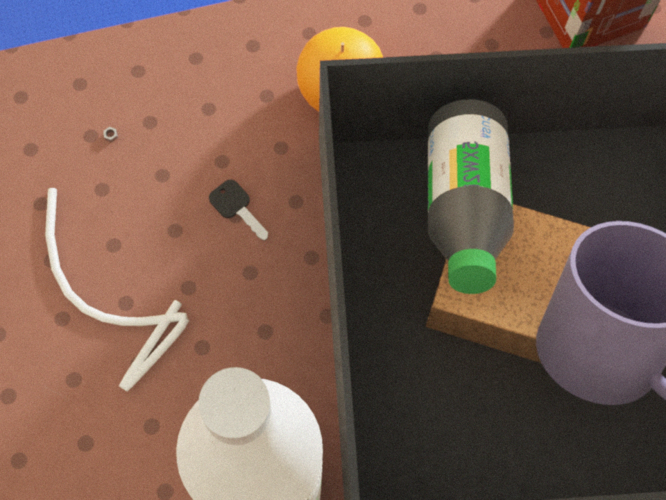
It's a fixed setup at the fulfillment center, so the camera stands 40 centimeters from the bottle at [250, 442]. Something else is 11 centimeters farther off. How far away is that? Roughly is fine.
51 centimeters
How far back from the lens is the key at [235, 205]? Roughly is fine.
approximately 70 centimeters
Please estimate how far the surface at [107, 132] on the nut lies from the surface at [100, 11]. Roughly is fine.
approximately 80 centimeters
